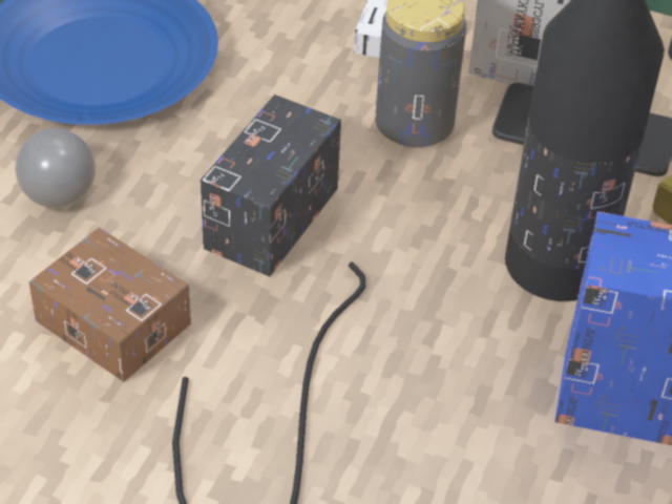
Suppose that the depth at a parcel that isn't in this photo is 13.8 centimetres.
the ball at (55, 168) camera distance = 122.5 centimetres
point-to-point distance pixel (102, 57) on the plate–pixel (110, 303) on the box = 35.1 centimetres
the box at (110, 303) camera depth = 113.7 centimetres
